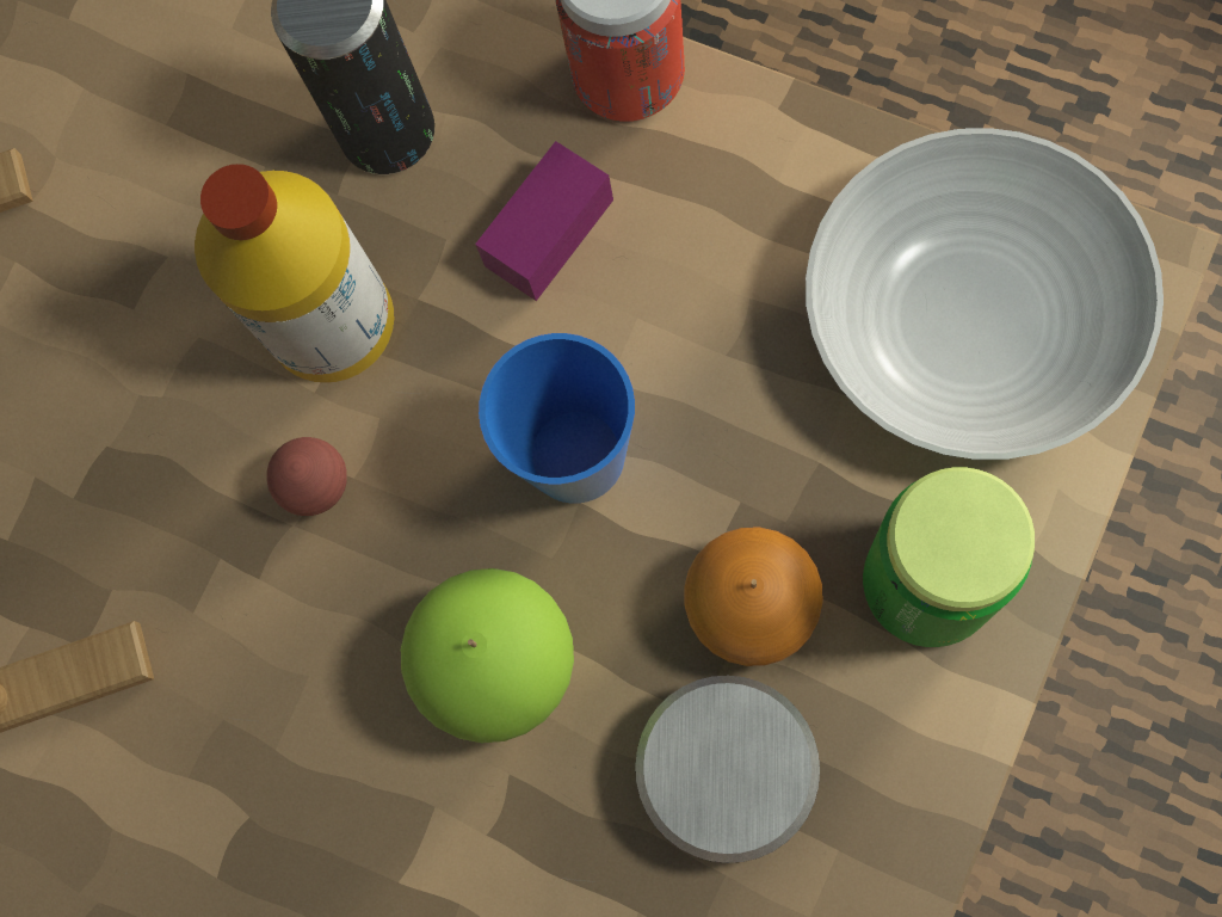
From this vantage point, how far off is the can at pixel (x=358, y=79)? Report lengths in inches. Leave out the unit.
28.6

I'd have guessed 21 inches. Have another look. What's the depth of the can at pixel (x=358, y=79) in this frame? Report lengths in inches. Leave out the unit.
28.6

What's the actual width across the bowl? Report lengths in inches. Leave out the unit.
6.7

